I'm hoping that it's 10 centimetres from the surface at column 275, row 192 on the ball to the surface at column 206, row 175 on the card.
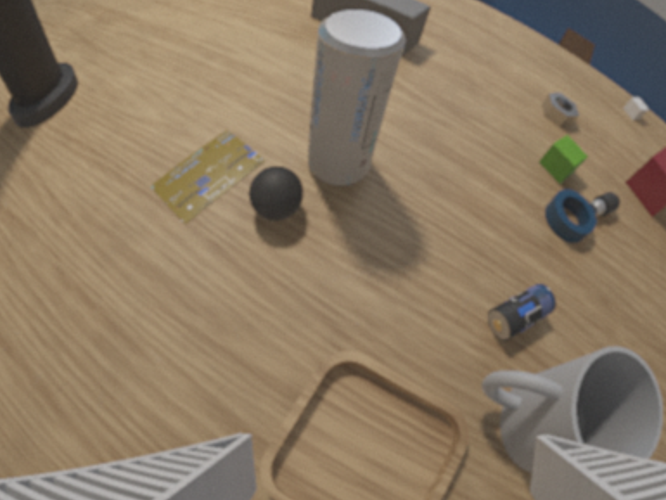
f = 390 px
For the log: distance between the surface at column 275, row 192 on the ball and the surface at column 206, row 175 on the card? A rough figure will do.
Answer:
Approximately 8 centimetres.
